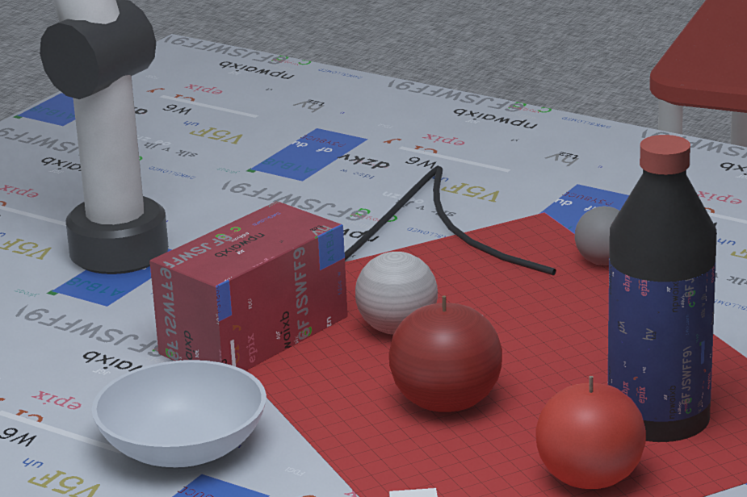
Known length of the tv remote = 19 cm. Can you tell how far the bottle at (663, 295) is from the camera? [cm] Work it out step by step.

Real size ≈ 19.4 cm
Edge pixels: (656, 441), (666, 135)
Size in the image = √((666 - 656)² + (441 - 135)²) = 306 px
Focal length ≈ 2170 px
Depth = focal length · real size / size in the image = 2170 · 19.4 / 306 = 137.6 cm
